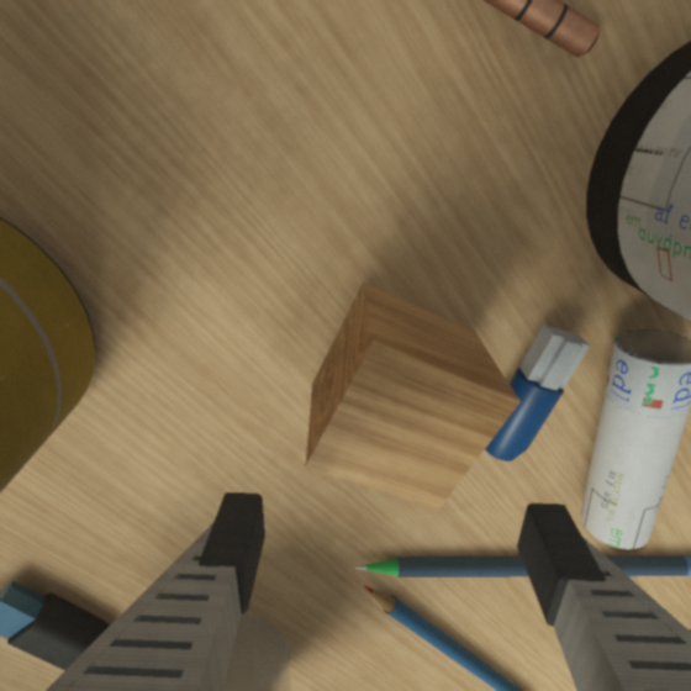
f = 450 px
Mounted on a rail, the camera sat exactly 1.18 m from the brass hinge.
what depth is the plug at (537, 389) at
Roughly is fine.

0.13 m

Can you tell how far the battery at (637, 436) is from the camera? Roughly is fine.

0.13 m

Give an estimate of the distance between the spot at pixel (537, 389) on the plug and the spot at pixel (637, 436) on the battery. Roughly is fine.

0.03 m

